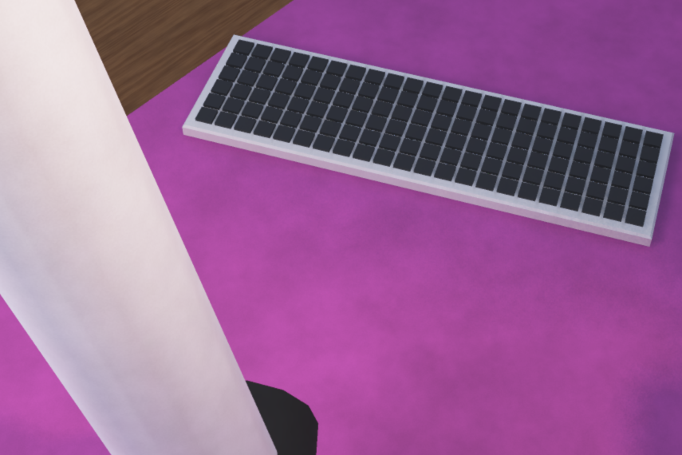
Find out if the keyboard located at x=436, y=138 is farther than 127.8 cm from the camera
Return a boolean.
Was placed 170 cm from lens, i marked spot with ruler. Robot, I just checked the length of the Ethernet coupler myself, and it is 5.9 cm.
True

